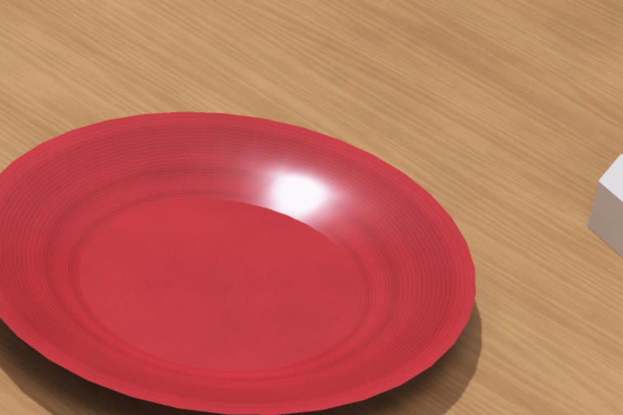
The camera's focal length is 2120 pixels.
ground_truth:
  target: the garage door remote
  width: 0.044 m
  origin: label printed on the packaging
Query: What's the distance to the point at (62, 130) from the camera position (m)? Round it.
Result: ~0.79 m
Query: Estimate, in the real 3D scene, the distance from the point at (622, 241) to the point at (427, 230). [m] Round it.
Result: ~0.08 m
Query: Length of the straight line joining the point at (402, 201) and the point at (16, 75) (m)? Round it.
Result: ~0.17 m
